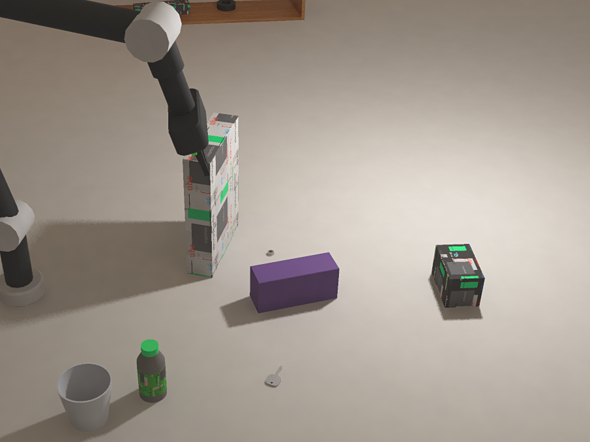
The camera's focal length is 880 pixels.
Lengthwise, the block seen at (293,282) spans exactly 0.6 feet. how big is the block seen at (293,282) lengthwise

0.6 feet

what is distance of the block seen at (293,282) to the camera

5.7 feet

